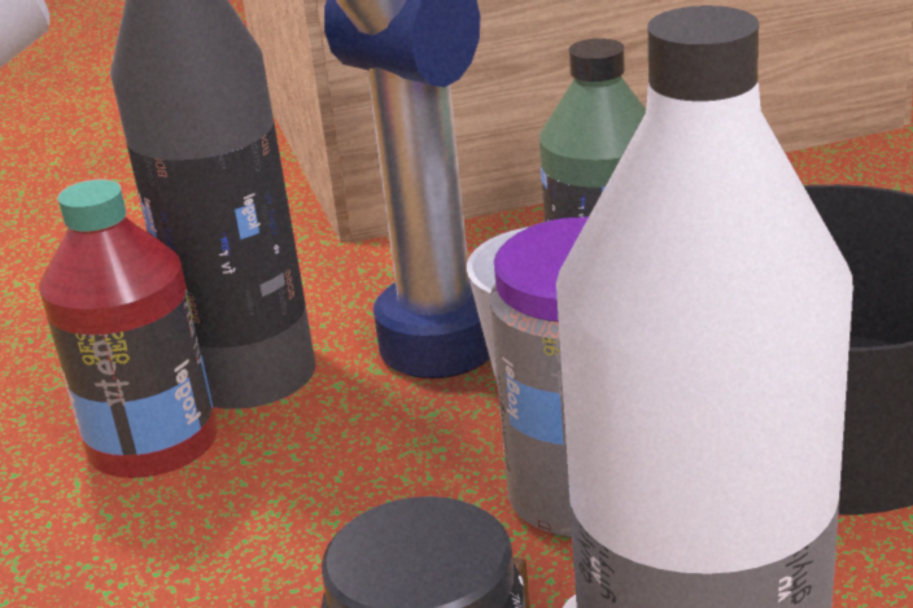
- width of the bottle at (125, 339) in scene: 68 millimeters.
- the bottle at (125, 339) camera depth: 731 millimeters.
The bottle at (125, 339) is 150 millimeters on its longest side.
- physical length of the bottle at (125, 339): 150 millimeters.
